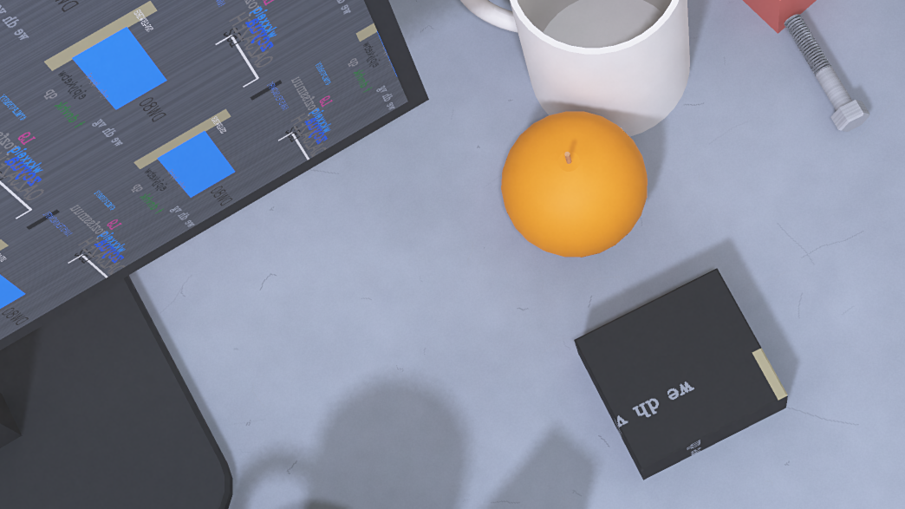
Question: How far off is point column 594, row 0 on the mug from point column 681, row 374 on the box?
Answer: 213 mm.

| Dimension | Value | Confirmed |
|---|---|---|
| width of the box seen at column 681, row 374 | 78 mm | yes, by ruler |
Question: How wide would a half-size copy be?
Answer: 39 mm.

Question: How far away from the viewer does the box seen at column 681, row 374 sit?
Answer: 860 mm.

